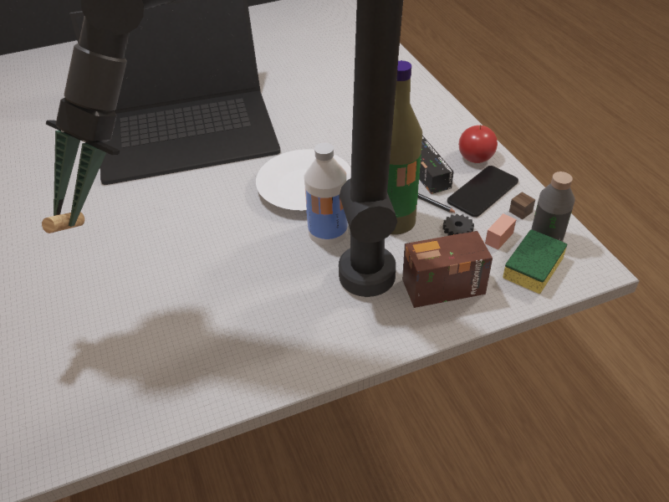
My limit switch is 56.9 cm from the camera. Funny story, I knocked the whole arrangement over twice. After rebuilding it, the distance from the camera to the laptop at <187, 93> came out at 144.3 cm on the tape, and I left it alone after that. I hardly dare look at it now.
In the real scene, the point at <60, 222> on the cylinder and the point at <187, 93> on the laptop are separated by 65 cm, point to point.
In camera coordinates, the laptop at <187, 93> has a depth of 144.3 cm.
